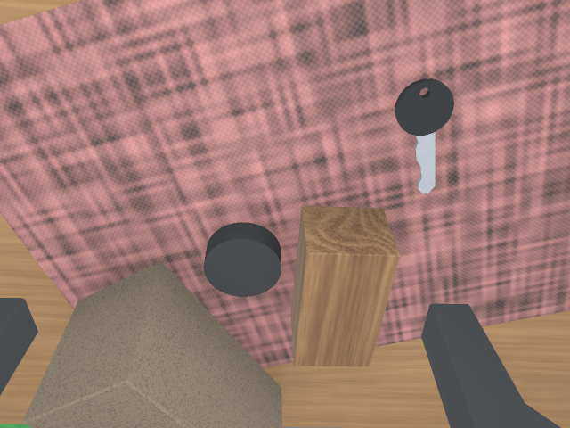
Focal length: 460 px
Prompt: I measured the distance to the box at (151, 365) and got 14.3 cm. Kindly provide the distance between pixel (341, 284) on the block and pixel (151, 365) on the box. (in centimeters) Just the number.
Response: 6.5

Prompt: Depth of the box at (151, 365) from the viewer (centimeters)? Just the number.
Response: 14.3

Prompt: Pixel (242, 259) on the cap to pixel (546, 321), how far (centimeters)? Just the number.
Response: 13.9

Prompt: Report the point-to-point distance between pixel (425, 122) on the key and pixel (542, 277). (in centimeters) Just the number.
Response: 9.3

